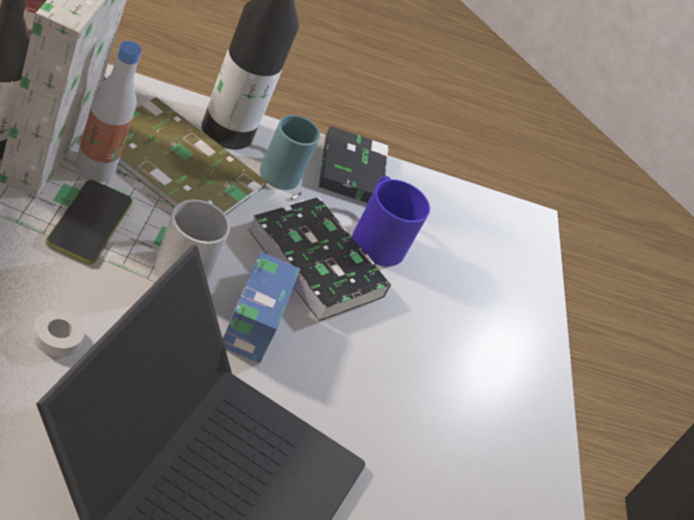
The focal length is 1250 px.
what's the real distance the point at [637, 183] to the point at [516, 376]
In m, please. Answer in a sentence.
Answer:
It's about 2.25 m.
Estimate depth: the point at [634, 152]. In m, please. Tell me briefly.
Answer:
About 4.05 m from the camera.
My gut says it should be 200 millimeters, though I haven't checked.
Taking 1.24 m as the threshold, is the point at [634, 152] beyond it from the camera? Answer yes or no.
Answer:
Yes
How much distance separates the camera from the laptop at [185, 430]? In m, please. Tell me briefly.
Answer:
Close to 1.58 m.
